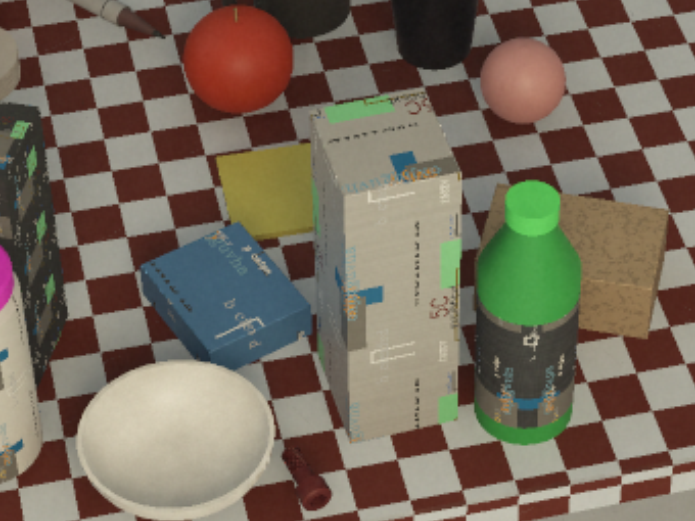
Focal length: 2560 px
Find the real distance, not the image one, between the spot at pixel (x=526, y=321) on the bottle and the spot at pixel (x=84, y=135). 0.4m
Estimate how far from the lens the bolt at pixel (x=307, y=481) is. 1.47m
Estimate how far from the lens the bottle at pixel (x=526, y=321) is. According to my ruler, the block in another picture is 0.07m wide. 1.43m
